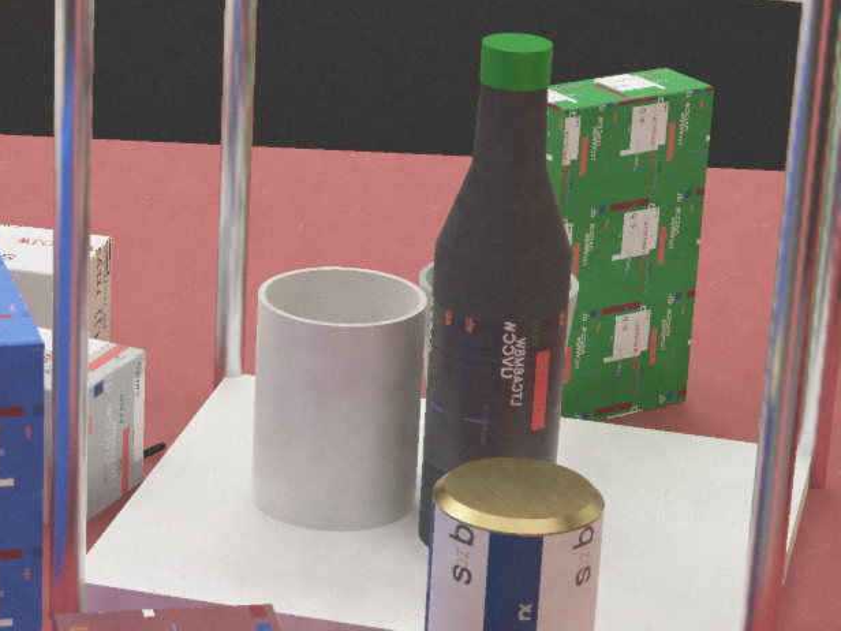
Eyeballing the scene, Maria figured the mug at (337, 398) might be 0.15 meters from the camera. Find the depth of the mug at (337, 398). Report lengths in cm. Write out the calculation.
Physical size ≈ 12.5 cm
Endpoints: (330, 531), (344, 267)
Apparent size = √((344 - 330)² + (531 - 267)²) = 264 px
Focal length ≈ 2990 px
Distance = focal length · physical size / apparent size = 2990 · 12.5 / 264 = 141.6 cm
